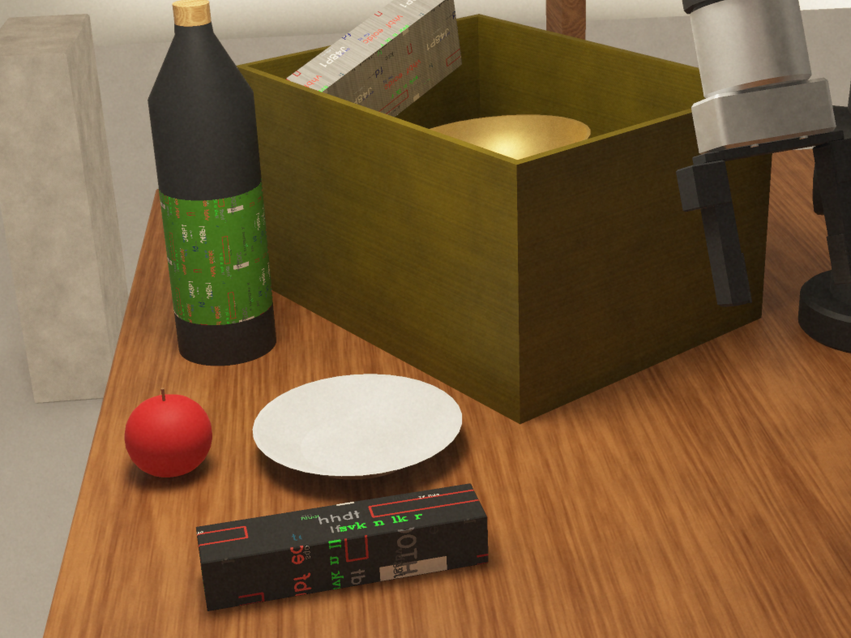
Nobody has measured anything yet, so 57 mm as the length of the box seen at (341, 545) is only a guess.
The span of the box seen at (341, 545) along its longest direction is 190 mm.
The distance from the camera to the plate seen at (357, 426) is 1145 mm.
